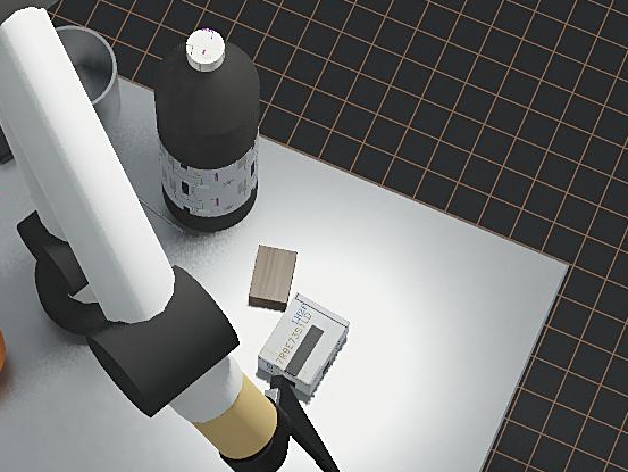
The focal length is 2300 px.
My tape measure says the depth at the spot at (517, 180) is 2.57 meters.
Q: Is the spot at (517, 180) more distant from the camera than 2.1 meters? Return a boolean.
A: True
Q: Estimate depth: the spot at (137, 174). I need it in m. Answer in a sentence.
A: The spot at (137, 174) is at a depth of 1.93 meters.
